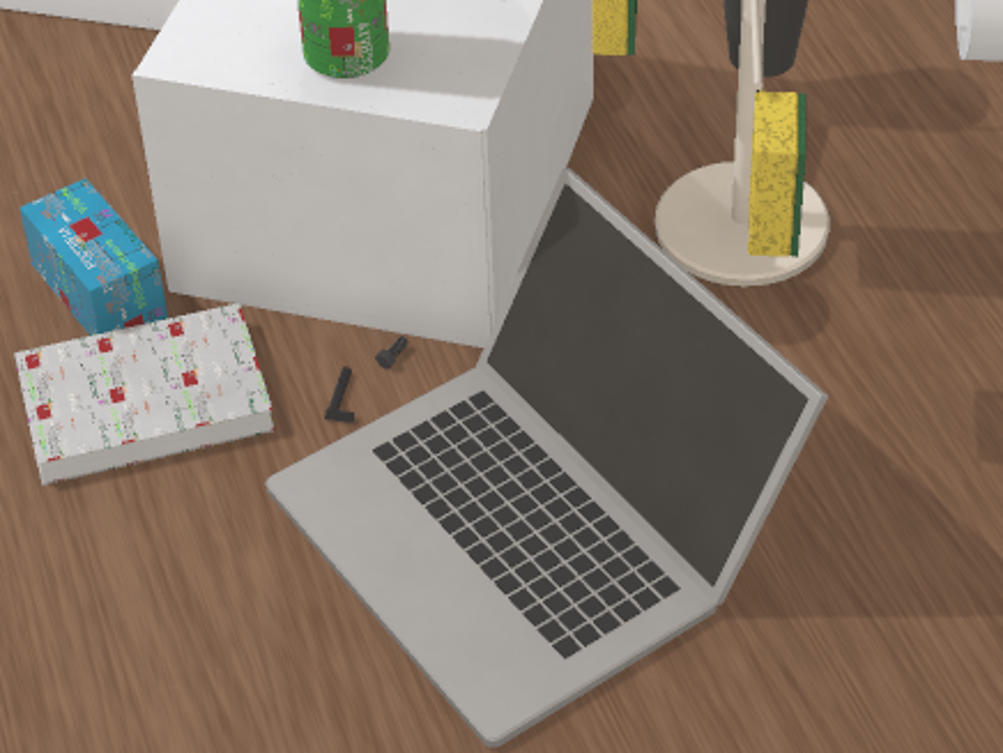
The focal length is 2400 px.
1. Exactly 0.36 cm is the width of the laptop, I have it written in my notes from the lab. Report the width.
Roughly 0.36 metres. The 0.36 cm figure must have the wrong number or unit.
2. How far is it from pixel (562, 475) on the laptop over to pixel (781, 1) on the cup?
~0.5 metres.
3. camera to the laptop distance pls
~1.93 metres.
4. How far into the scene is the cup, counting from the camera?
~2.16 metres.
